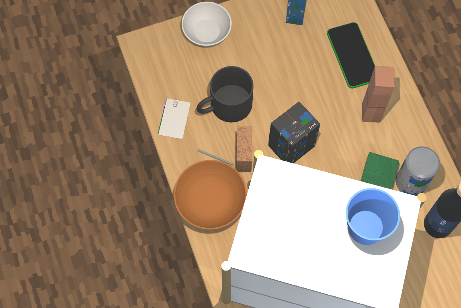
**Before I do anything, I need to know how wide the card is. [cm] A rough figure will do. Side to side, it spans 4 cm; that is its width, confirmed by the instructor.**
4

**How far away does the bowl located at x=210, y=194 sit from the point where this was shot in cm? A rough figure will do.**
136

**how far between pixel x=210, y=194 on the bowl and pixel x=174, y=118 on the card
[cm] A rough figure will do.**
14

